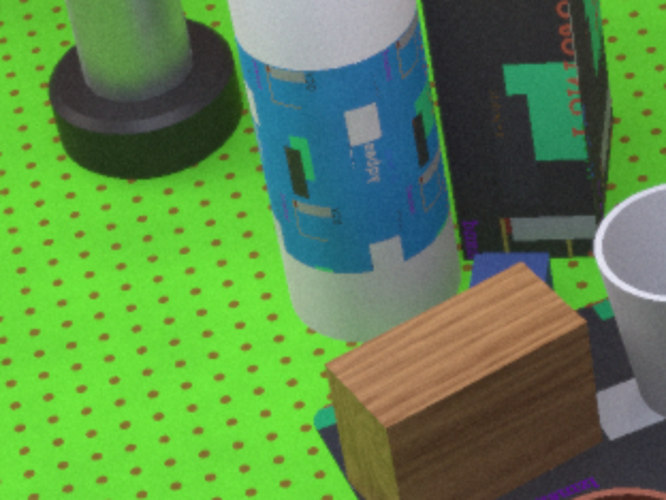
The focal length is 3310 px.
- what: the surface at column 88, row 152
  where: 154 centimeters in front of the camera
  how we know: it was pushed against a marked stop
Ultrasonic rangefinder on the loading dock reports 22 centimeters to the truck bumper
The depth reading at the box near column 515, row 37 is 138 centimeters.
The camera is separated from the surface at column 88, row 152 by 154 centimeters.
